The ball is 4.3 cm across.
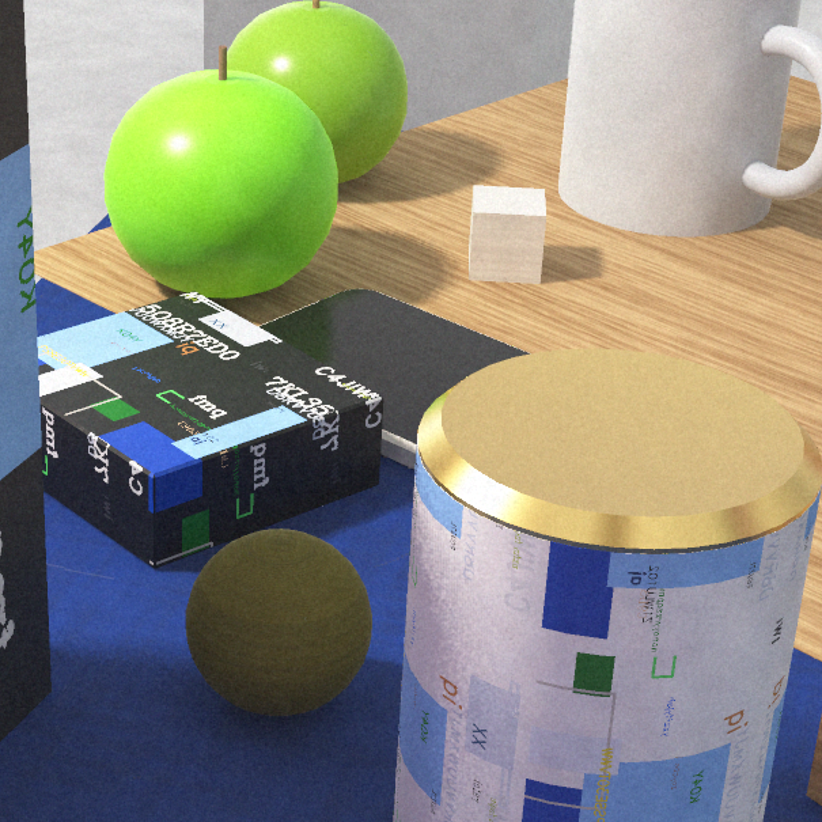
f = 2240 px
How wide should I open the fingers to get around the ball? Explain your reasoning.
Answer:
Real size ≈ 4.3 cm, as given
There's nothing to calculate: the width is 4.3 cm.
